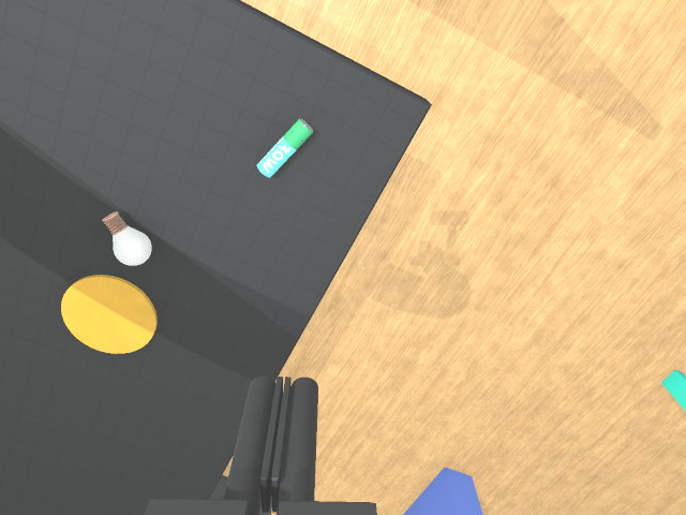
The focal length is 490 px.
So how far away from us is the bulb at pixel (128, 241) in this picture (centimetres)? 39 centimeters
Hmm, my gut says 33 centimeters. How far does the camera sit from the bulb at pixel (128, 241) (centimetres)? 39 centimeters
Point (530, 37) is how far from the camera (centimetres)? 117 centimeters
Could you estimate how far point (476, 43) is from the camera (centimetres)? 117 centimeters
